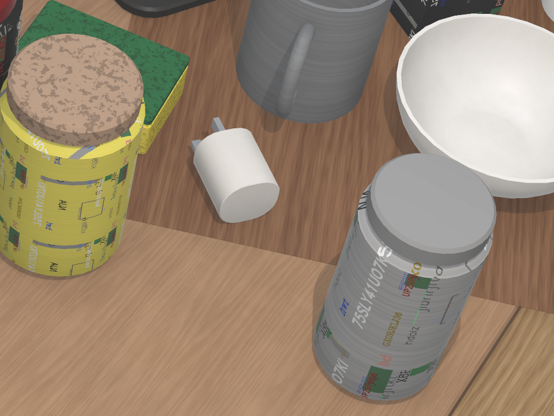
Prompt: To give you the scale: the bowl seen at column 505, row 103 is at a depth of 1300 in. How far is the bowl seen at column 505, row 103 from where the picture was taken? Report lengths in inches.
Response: About 46.8 in, going by the photo. Is 1300 in a typo?

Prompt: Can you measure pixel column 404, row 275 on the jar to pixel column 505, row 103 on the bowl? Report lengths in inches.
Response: 12 in

